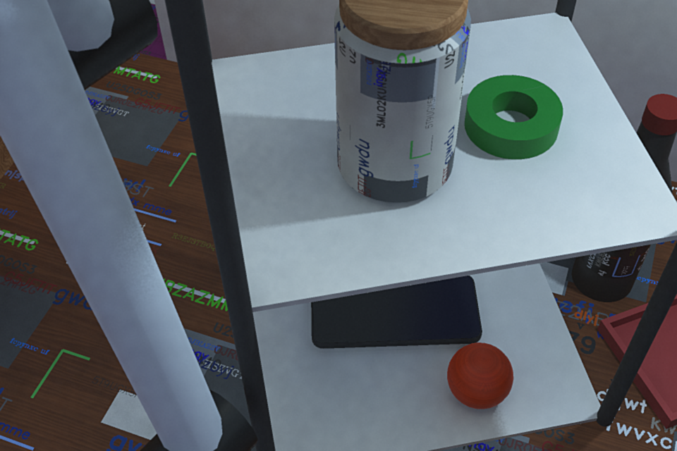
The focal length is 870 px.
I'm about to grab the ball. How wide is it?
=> 2.2 inches.
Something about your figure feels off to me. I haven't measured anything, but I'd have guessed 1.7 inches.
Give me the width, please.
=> 2.2 inches.
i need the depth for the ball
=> 28.8 inches.
